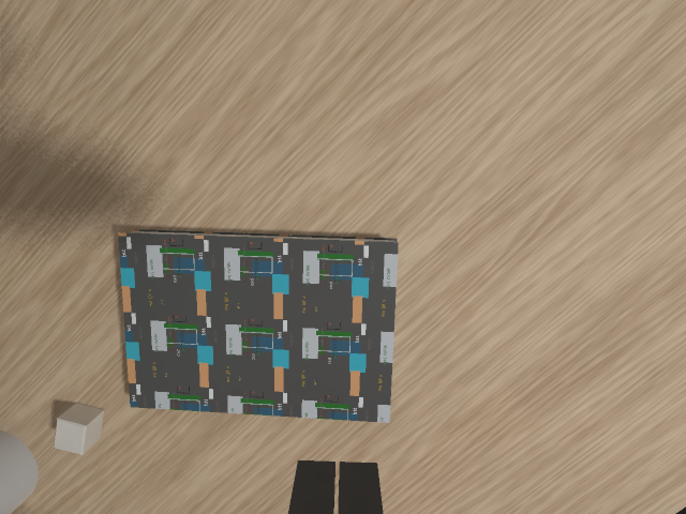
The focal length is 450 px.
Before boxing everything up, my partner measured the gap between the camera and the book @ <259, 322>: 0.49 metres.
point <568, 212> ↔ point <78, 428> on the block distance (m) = 0.593
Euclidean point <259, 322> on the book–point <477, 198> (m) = 0.267
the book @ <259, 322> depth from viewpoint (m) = 0.49
